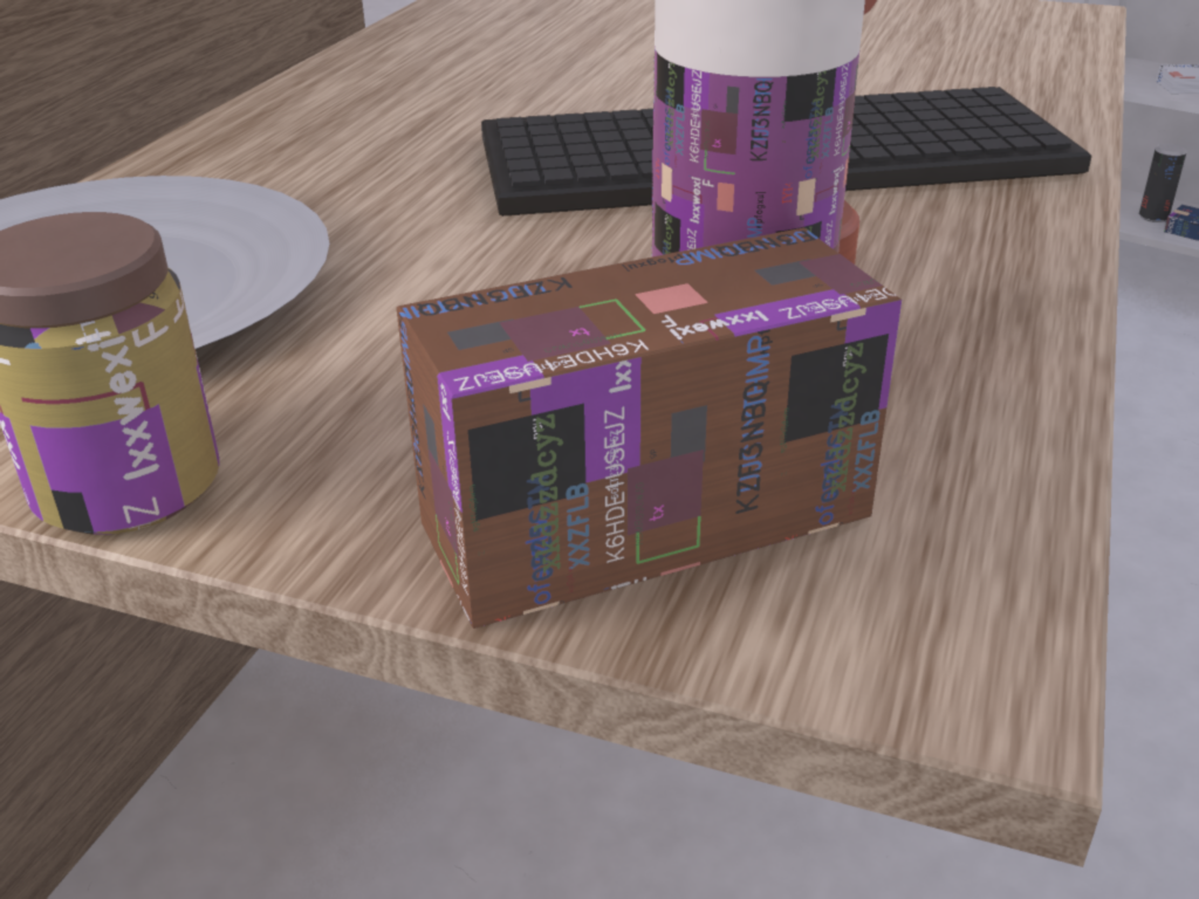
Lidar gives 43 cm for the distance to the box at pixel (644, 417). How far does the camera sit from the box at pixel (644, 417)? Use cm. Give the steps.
Depth = 43.0 cm, as given
So the depth is 43.0 cm.
